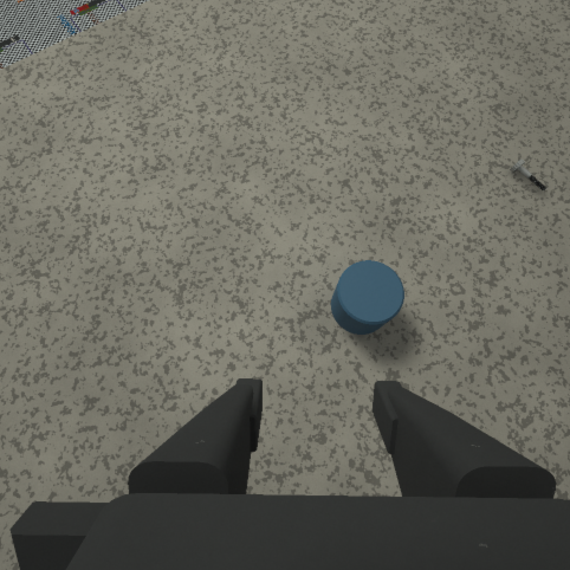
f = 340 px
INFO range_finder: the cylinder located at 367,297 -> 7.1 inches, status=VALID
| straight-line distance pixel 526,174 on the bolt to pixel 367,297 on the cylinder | 6.4 inches |
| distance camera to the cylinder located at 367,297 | 7.1 inches |
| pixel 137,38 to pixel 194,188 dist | 6.4 inches |
